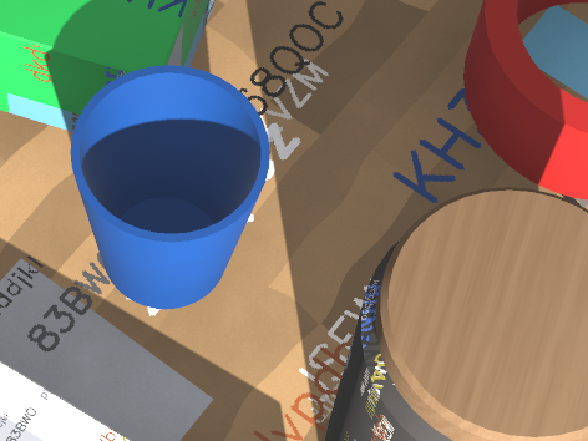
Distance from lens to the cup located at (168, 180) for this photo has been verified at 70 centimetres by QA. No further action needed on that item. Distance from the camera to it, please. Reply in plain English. It's 70 centimetres.
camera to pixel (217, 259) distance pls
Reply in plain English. 65.7 centimetres.
